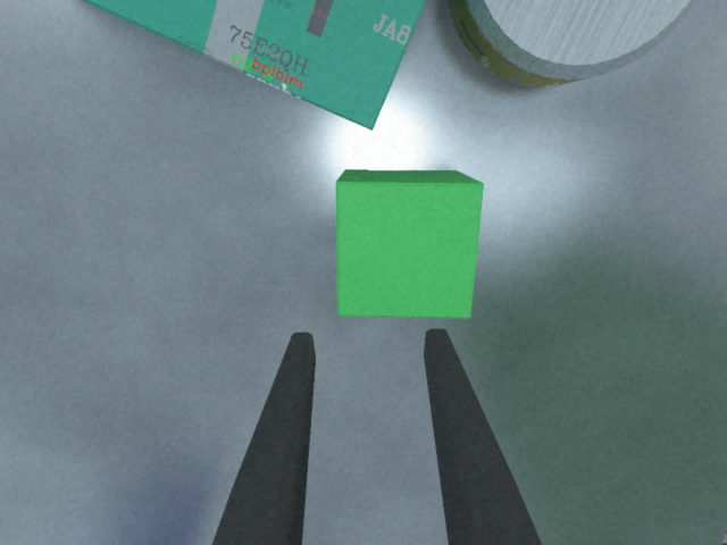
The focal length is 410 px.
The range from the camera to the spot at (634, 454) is 23.6 centimeters.
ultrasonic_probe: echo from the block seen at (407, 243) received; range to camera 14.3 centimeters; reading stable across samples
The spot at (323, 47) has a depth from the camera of 12.5 centimeters.
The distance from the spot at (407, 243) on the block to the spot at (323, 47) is 6.7 centimeters.
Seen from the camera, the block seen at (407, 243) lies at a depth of 14.3 centimeters.
